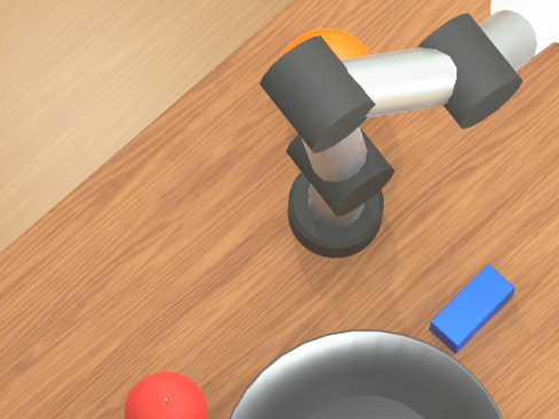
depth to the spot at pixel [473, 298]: 3.48 m
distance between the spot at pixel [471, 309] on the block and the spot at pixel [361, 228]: 0.11 m
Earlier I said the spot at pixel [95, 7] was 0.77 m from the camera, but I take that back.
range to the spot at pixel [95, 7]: 4.45 m
